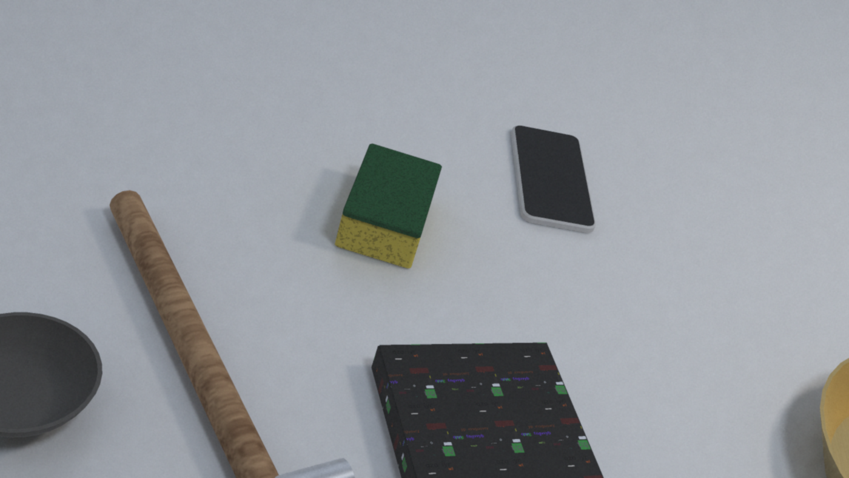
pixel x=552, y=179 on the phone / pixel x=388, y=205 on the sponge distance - 205 mm.
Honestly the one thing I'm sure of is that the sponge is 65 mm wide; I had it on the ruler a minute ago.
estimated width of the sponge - 65 mm.
